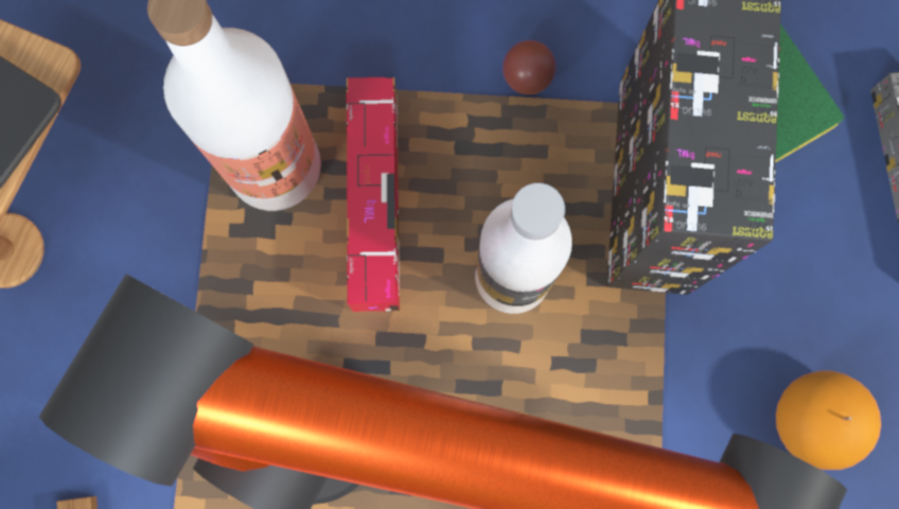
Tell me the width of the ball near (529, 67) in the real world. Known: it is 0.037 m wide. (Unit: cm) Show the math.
Real span = 3.7 cm (from the question)
So the width is 3.7 cm.
